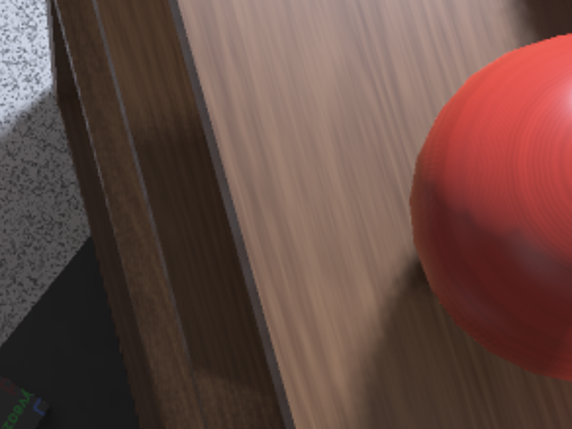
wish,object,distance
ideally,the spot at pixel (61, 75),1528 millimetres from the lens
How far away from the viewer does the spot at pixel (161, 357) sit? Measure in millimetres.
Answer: Approximately 739 millimetres
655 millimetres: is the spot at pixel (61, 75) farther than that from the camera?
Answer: Yes
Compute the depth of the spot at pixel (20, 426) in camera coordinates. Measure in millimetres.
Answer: Approximately 900 millimetres
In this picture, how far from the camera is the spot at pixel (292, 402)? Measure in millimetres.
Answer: Approximately 360 millimetres
